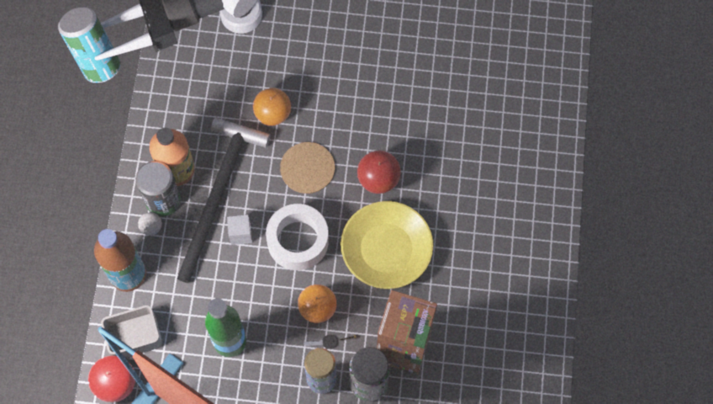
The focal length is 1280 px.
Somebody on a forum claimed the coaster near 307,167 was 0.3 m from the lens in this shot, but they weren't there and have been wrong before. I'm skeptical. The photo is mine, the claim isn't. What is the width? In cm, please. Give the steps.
Distance from the camera ≈ 241.7 cm
Endpoints: (280, 167), (334, 167)
Apparent size = 334 - 280 = 54 px
Actual size = distance from the camera * apparent size / focal length = 241.7 * 54 / 1280 = 10.2 cm
